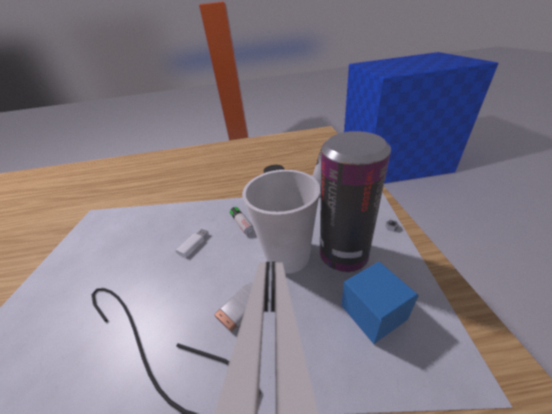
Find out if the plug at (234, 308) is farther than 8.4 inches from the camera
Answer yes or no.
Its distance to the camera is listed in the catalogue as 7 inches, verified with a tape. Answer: no
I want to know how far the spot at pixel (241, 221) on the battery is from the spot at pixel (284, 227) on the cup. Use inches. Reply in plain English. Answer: 3.6 inches
